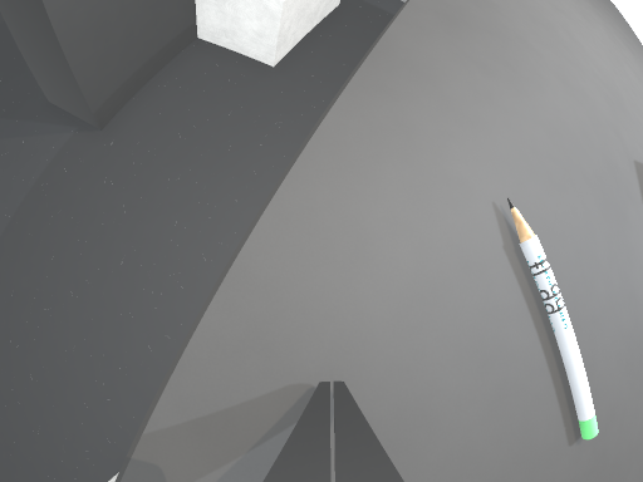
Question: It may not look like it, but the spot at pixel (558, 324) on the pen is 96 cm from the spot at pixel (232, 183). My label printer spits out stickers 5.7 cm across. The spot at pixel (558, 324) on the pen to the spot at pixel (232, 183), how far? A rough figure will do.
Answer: 96 cm

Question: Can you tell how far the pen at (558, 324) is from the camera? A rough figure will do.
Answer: 11 cm

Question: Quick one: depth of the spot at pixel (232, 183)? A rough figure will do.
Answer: 97 cm

